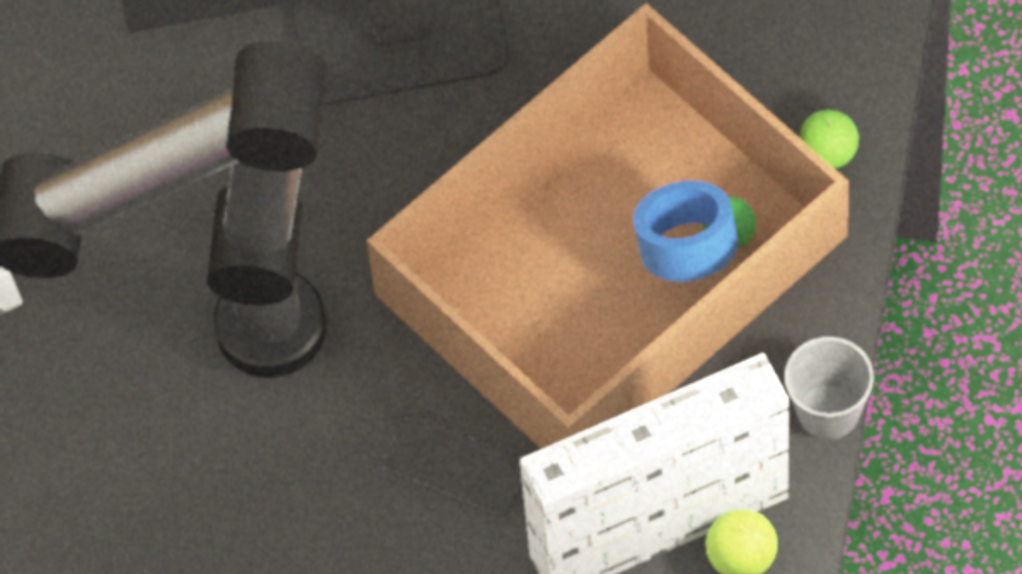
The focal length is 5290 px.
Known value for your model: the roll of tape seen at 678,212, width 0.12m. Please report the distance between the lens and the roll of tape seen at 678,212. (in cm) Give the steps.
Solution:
Actual size = 12.0 cm (given)
Endpoints: (637, 240), (734, 221)
Apparent size = sqrt((734 - 637)^2 + (240 - 221)^2) = 99 px
Depth = focal length * actual size / apparent size = 5290 * 12.0 / 99 = 641.2 cm
